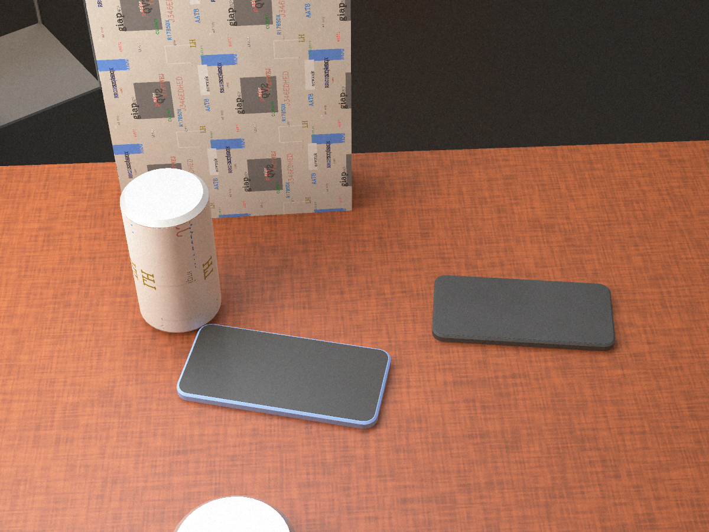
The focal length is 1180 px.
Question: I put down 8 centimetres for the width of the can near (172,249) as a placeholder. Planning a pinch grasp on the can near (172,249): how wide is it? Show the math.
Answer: Distance ≈ 89.6 cm
Endpoints: (130, 257), (214, 243)
Span in pixels = √((214 − 130)² + (257 − 243)²) = 85 px
True span = distance × span in pixels ÷ focal length = 89.6 × 85 ÷ 1180 = 6.5 cm
